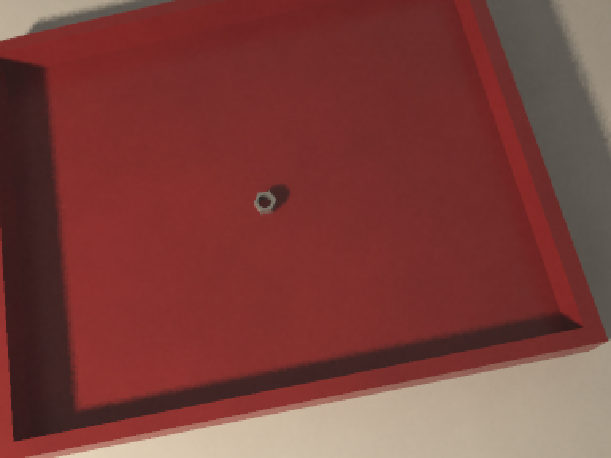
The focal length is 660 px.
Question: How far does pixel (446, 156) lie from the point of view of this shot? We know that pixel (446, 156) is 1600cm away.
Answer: About 33.4cm, going by the photo. Is 1600cm a typo?

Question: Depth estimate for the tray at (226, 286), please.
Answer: 31.5cm

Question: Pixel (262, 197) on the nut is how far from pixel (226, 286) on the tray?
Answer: 4.8cm

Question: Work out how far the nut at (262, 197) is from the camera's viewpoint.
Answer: 32.8cm

